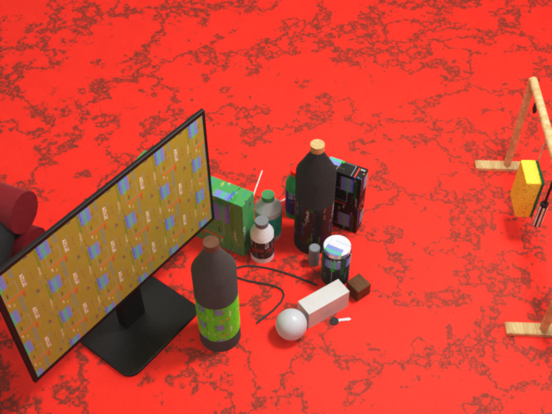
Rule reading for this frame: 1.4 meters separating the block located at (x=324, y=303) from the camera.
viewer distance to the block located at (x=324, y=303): 1.4 meters
